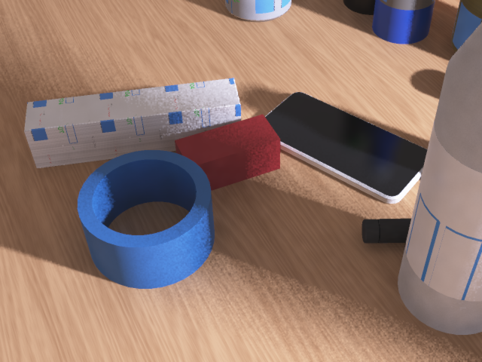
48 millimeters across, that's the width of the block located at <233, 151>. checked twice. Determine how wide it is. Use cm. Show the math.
Physical size ≈ 4.8 cm, as given
There's nothing to calculate: the width is 4.8 cm.
